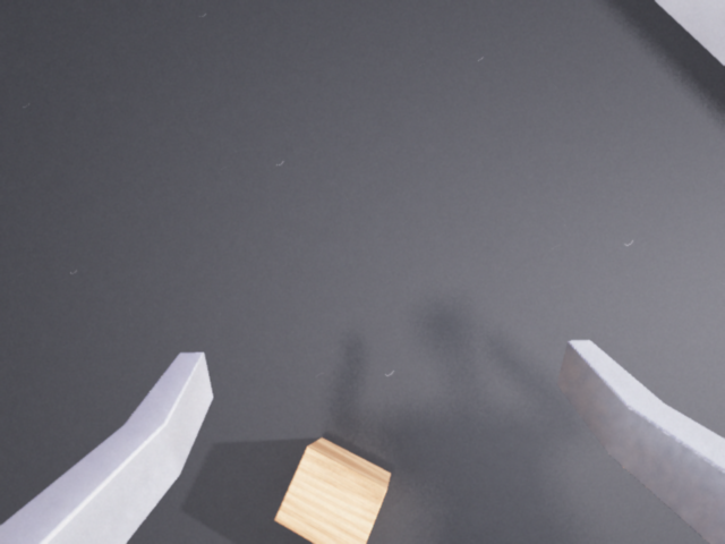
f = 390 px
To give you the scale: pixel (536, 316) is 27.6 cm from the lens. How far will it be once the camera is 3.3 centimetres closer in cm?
24.3 centimetres
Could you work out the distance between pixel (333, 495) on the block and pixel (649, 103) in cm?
36.5 centimetres
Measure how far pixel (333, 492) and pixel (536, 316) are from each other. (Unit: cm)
17.5 centimetres
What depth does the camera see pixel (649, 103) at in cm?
31 centimetres
